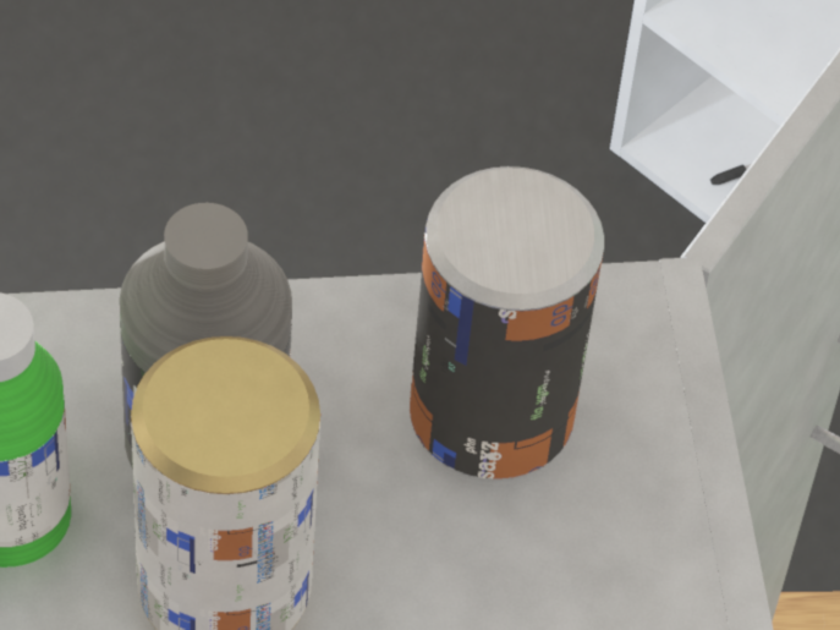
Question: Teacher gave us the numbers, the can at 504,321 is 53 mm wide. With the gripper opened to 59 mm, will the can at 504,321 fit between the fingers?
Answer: yep

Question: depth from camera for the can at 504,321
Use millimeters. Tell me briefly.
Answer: It's 920 mm away.

